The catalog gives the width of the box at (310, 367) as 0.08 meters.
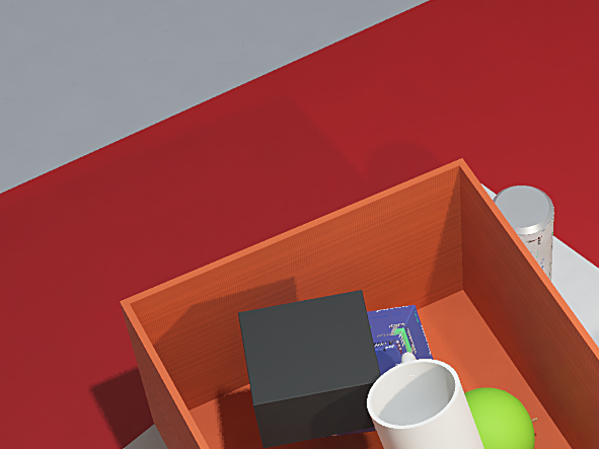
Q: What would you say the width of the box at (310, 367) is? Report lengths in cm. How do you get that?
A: True size = 8.0 cm (from the question)
There's nothing to calculate: the width is 8.0 cm.
